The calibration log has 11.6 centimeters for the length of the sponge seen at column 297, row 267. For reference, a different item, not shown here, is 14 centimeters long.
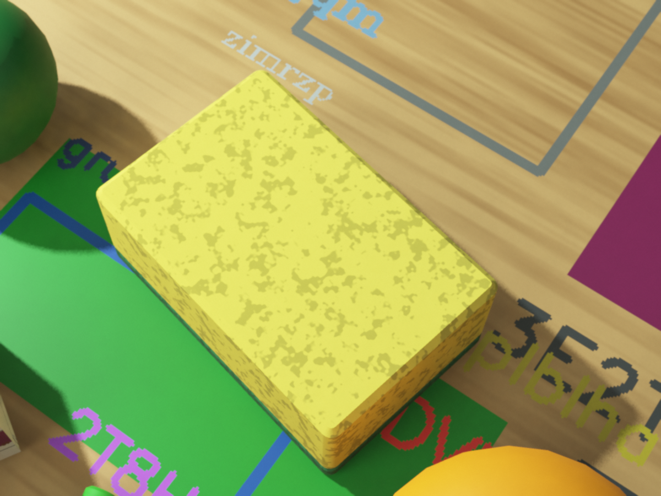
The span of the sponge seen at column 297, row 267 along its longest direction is 11.6 centimeters.
